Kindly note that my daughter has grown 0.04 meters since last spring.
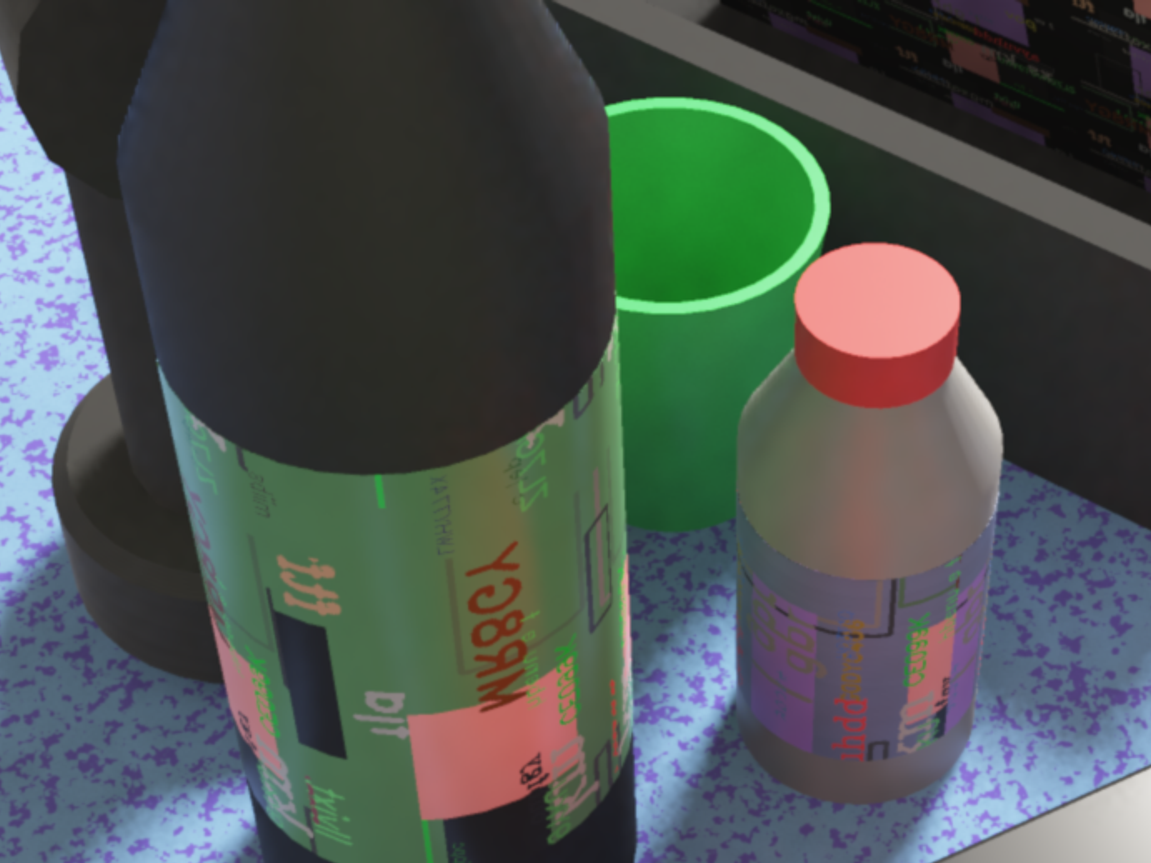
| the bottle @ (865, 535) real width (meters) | 0.05 |
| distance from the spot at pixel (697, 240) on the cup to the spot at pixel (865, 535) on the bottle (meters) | 0.14 |
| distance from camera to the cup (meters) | 0.64 |
